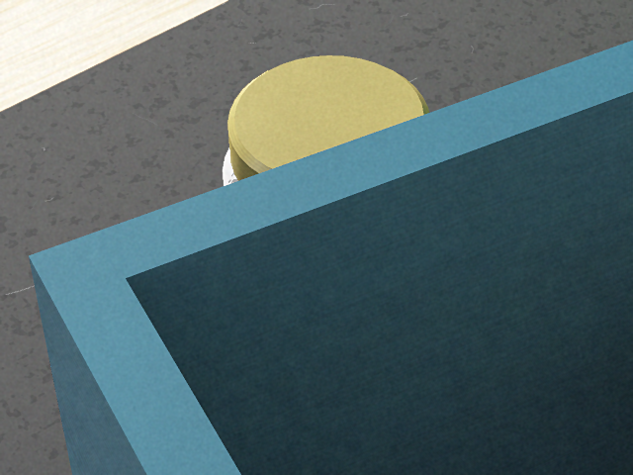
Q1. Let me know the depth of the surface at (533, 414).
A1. 0.403 metres

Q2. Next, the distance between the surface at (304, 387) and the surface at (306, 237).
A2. 0.044 metres

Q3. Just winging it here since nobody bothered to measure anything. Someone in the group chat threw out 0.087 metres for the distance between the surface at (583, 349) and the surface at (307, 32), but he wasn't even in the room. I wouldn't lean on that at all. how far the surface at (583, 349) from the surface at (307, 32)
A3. 0.339 metres

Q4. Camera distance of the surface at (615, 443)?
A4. 0.431 metres

